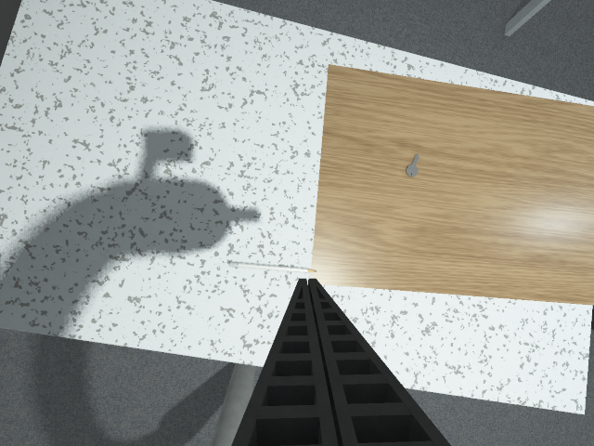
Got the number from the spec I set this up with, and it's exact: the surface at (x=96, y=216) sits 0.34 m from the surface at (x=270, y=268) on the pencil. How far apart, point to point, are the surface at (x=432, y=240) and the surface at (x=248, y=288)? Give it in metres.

About 0.396 m.

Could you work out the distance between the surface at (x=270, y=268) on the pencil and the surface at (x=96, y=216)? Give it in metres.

0.34 m.

